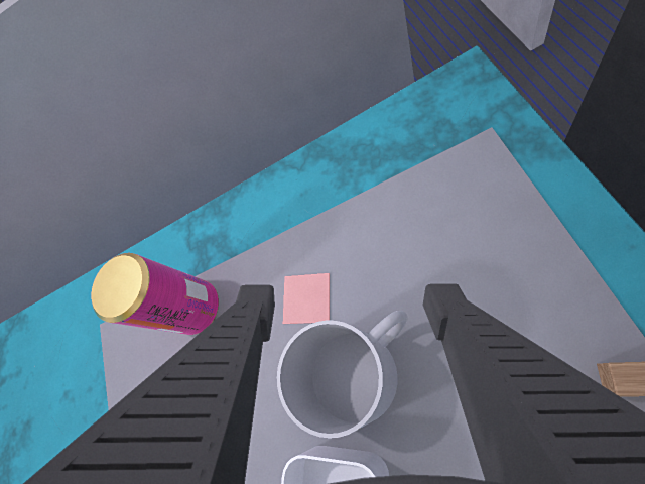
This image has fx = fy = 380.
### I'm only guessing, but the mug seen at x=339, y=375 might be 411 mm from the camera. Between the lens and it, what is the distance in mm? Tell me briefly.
Around 378 mm.

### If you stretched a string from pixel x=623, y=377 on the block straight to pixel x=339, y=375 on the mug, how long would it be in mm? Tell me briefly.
Looks like 231 mm.

